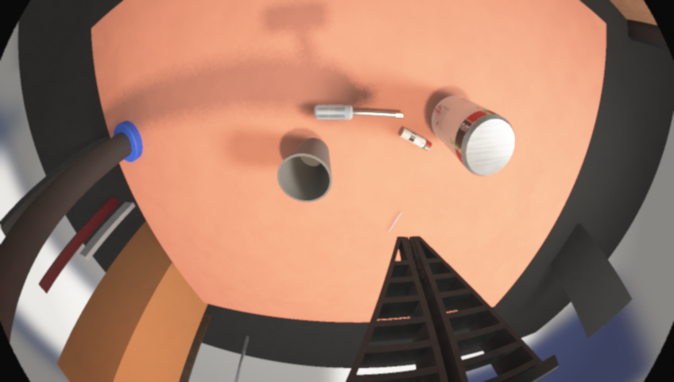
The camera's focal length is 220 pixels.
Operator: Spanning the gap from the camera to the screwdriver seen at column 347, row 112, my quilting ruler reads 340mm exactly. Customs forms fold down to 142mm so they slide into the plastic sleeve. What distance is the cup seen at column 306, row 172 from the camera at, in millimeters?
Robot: 400mm.
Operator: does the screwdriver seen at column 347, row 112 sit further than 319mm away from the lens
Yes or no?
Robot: Yes.
